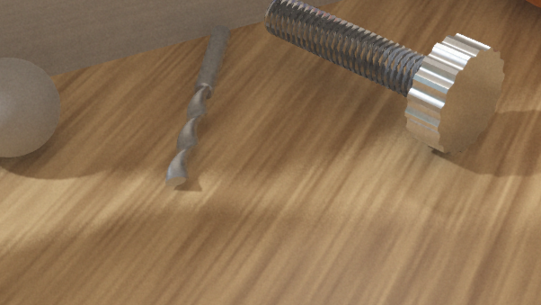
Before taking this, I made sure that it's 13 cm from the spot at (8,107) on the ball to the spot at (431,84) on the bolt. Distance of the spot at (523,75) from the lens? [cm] 41.7 centimetres from the camera.
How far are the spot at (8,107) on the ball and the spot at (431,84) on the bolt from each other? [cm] I get 13 centimetres.
